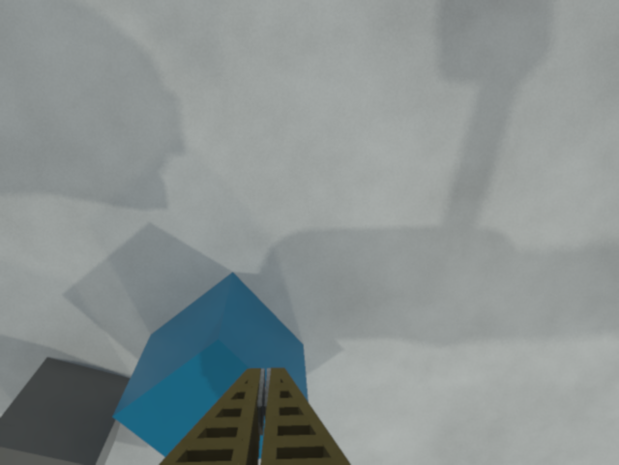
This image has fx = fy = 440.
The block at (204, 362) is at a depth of 6.4 inches.
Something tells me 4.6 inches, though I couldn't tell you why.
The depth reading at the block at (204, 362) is 6.4 inches.
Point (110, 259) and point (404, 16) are 6.5 inches apart.
